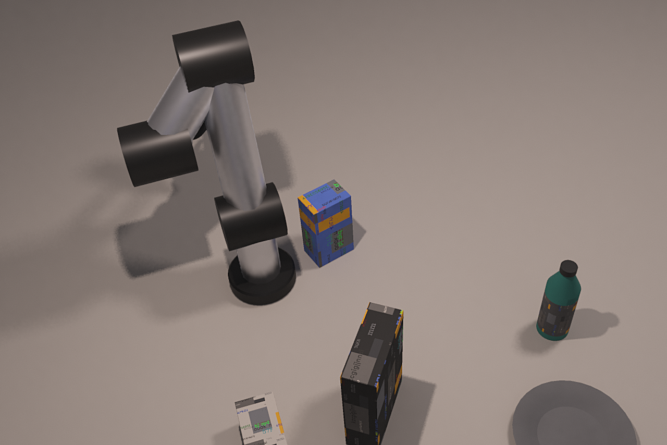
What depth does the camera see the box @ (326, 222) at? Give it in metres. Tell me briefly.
The box @ (326, 222) sits about 1.48 m away.
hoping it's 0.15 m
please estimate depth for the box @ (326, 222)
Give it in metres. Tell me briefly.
Somewhere near 1.48 m.
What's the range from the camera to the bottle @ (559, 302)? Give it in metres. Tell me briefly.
The depth is 1.32 m.
